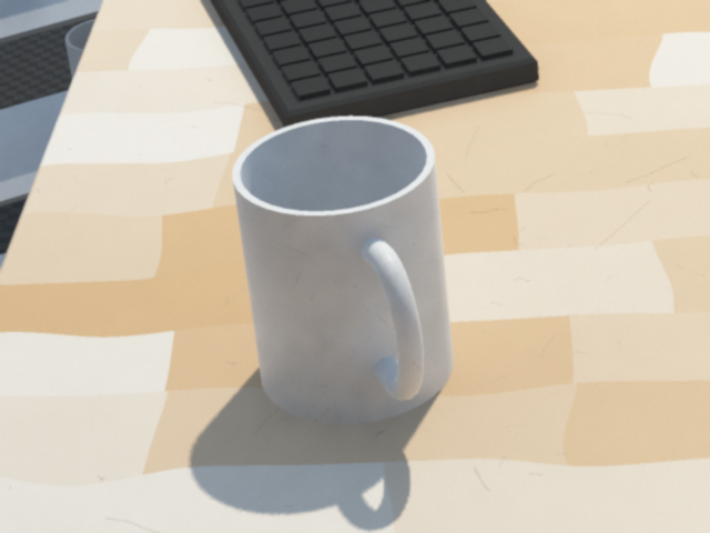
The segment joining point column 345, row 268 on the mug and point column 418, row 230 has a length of 1.3in.
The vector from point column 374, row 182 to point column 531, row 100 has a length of 8.5in.
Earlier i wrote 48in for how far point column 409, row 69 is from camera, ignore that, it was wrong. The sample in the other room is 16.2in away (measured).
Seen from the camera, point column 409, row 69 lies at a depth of 45.5in.
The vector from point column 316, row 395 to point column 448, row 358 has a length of 2.3in.
